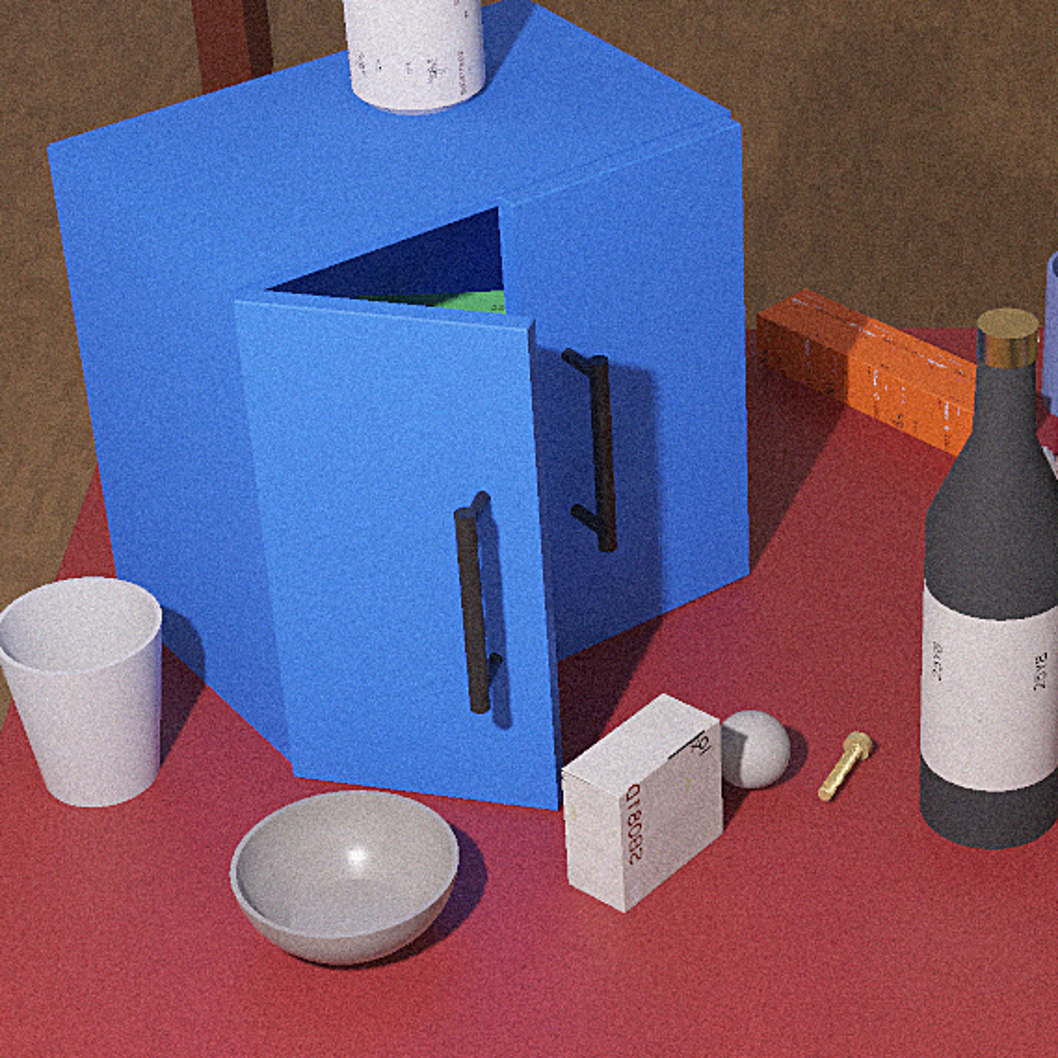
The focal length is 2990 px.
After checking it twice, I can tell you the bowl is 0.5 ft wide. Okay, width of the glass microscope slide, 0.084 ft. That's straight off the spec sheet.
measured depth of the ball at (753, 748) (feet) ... 7.1
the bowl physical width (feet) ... 0.5
